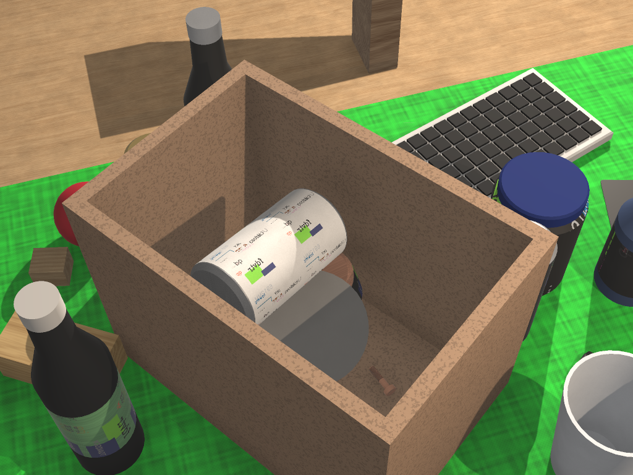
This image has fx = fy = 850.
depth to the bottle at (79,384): 614mm
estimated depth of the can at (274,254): 643mm
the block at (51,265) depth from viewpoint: 834mm
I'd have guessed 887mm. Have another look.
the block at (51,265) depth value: 834mm
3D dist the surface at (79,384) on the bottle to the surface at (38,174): 1641mm
